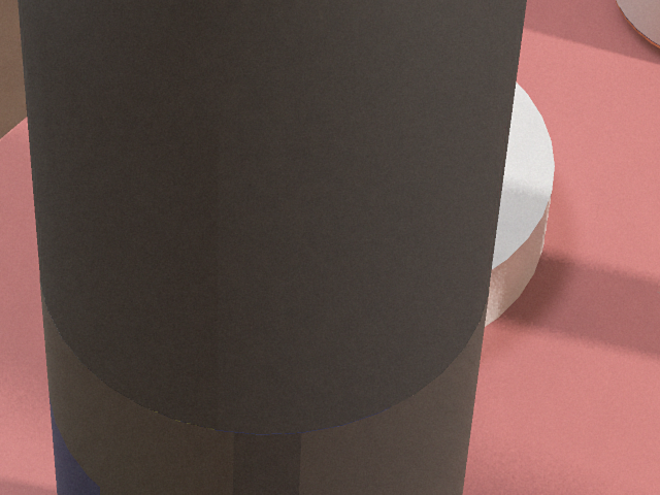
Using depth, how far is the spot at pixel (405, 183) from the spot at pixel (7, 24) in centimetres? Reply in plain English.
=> Roughly 89.1 cm in a straight line.
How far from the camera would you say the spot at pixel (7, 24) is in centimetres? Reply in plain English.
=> Close to 126 cm.
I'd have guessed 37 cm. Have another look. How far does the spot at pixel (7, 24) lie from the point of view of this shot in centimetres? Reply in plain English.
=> It's roughly 126 cm from the lens.
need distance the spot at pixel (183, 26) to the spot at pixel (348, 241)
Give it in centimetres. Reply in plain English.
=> The distance is about 5 cm.
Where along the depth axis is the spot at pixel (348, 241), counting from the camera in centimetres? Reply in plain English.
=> About 39.9 cm from the camera.
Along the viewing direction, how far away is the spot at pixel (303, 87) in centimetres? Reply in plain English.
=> I'd say 37.5 cm.
